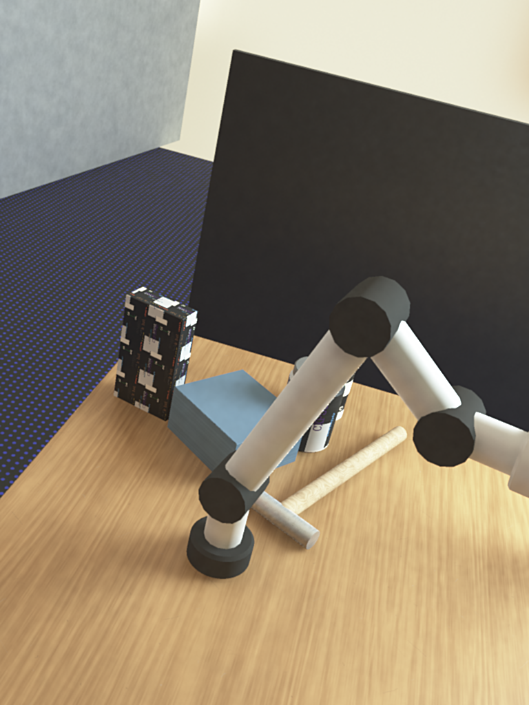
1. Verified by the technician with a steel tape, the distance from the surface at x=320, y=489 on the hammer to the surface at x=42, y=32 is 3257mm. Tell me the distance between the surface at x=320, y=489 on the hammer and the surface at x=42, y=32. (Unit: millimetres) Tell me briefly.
3257mm, going by the figure you gave.
